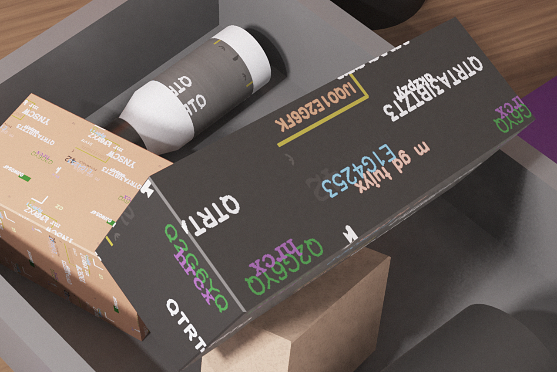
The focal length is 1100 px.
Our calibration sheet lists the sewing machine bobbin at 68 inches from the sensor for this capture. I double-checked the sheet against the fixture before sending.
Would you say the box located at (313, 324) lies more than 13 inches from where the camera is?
Yes.
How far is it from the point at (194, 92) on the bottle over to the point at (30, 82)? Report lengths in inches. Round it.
4 inches.
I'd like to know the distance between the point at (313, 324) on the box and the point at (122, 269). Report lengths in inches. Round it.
4 inches.
